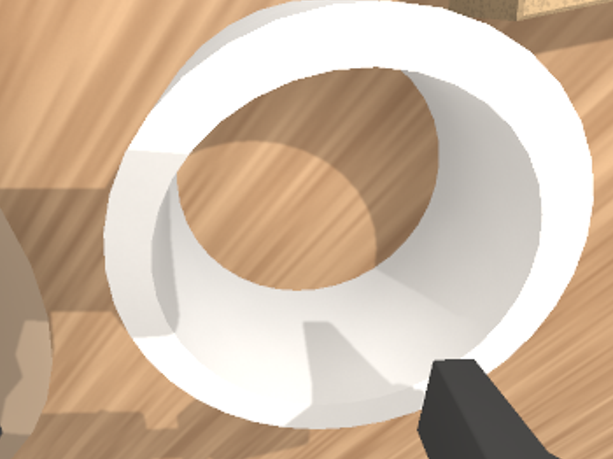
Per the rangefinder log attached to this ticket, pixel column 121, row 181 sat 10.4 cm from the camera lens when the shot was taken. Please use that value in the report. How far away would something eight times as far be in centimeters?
83.2

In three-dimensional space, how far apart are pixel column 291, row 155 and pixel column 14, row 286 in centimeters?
11.9

